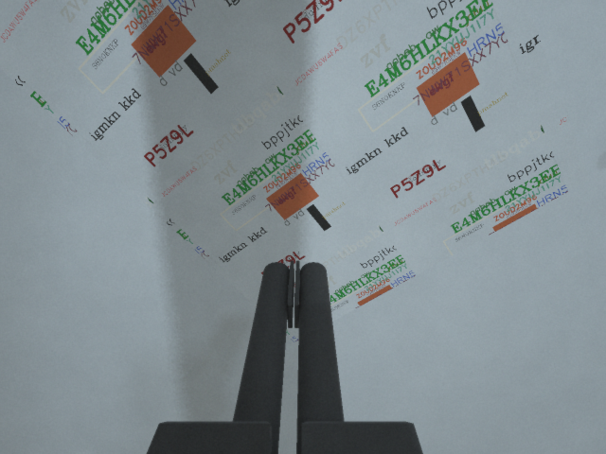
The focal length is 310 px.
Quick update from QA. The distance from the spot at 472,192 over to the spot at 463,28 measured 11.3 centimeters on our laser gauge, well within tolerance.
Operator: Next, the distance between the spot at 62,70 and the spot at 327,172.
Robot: 19 centimeters.
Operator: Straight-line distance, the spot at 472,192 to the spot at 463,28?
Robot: 11.3 centimeters.
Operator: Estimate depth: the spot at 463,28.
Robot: 19.5 centimeters.
